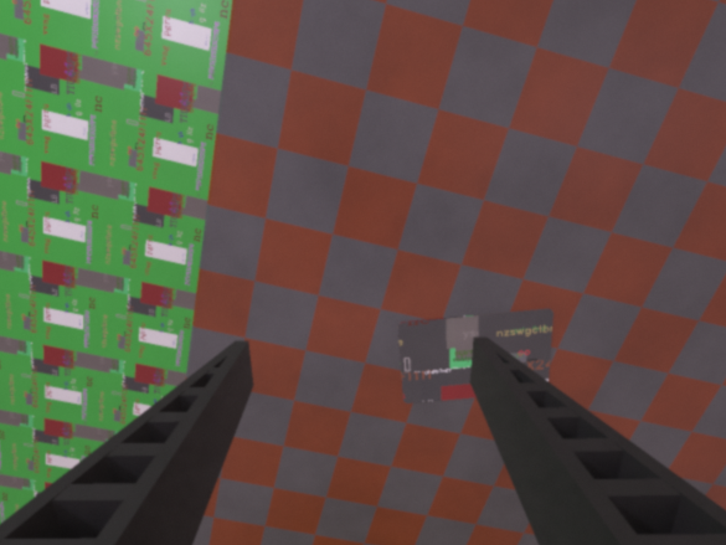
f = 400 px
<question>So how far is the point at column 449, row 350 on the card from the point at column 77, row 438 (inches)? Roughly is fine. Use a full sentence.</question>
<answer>The 3D distance between the point at column 449, row 350 on the card and the point at column 77, row 438 comes to 48 inches.</answer>
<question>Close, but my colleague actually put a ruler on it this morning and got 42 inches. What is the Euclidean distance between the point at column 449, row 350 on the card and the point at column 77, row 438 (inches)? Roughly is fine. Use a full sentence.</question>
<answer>The straight-line distance between the point at column 449, row 350 on the card and the point at column 77, row 438 is 42 inches.</answer>
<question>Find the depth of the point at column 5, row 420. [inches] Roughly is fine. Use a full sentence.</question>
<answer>Measured from the camera, the point at column 5, row 420 is 35 inches away.</answer>
